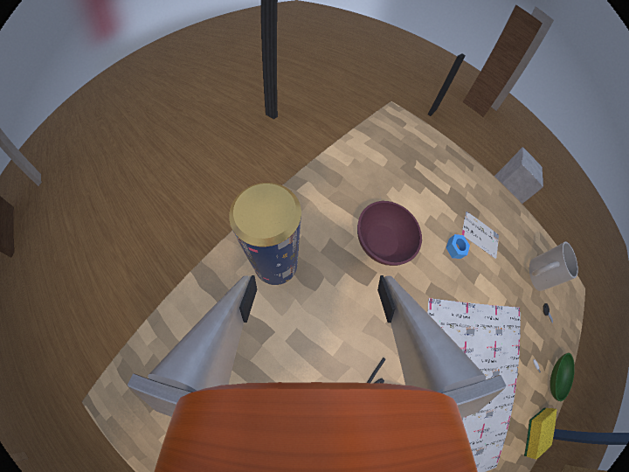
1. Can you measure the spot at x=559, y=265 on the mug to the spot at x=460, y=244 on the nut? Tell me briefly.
Estimated: 21.3cm.
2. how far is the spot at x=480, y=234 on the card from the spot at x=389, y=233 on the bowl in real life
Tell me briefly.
It comes to 18.5cm.
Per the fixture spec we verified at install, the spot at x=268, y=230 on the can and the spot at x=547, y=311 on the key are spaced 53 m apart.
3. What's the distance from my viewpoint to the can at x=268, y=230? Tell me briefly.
Estimated at 15.5cm.
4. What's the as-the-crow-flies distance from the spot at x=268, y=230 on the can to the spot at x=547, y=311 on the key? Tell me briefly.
I think there's been a mix-up: it looks like 53cm, not 53 m.
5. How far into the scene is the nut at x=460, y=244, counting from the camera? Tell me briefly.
Around 31.3cm.
